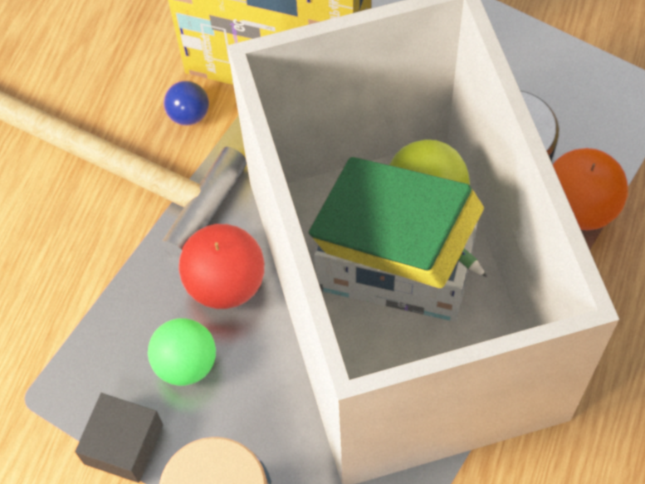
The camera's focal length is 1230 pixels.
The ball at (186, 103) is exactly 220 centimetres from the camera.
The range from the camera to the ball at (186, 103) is 220 centimetres.
